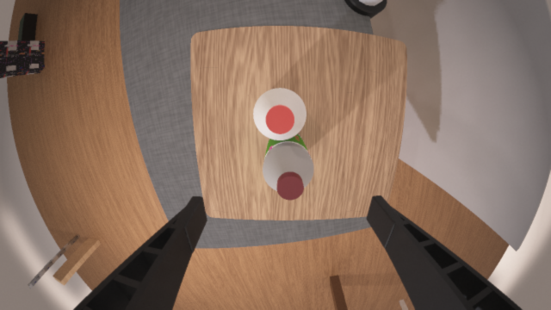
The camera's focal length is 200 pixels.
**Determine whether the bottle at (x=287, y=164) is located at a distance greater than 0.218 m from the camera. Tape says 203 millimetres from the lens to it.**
no

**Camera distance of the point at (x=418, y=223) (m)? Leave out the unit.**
1.196

